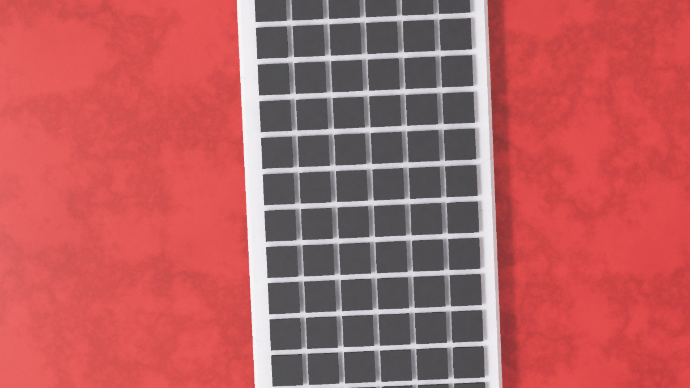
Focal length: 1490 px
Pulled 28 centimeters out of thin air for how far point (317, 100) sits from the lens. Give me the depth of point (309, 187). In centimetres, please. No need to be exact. 77 centimeters
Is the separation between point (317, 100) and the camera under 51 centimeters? no
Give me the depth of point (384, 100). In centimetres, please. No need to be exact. 77 centimeters
